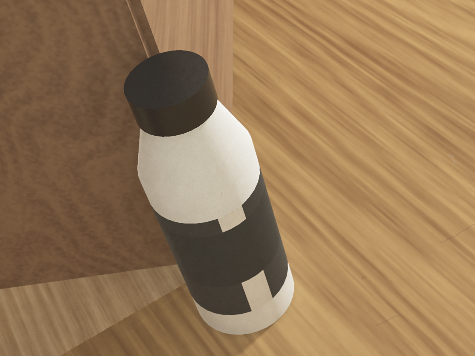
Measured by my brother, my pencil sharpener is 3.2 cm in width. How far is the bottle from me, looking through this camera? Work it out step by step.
Real size ≈ 4.3 cm
Edges: (152, 209), (262, 175)
Size in pixels = √((262 - 152)² + (209 - 175)²) = 115 px
Focal length ≈ 860 px
Depth = focal length · real size / size in pixels = 860 · 4.3 / 115 = 32.2 cm
